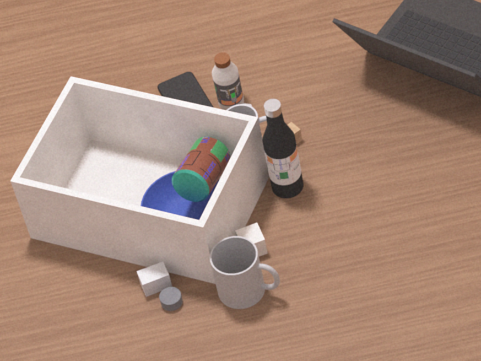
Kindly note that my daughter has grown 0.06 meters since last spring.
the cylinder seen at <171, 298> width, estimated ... 0.04 meters
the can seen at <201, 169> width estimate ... 0.07 meters
